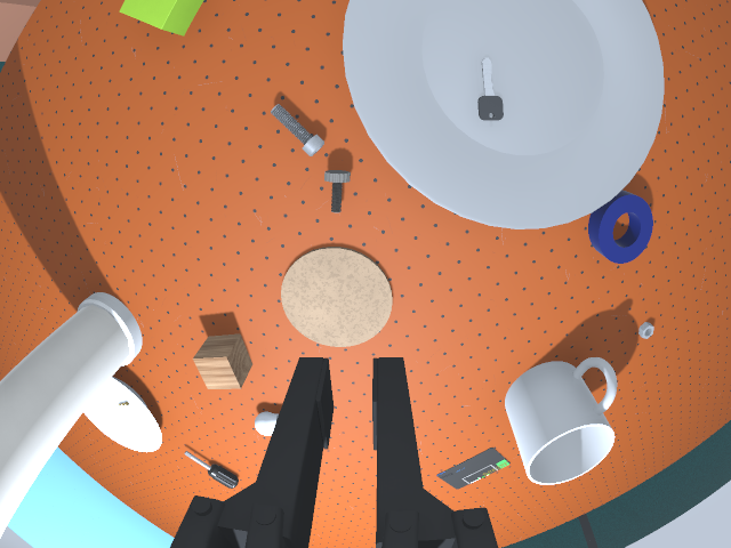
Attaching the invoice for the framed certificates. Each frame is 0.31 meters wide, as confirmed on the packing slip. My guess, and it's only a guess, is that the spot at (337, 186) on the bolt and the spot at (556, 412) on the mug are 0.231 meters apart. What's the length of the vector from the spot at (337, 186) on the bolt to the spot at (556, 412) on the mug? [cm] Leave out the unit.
26.9

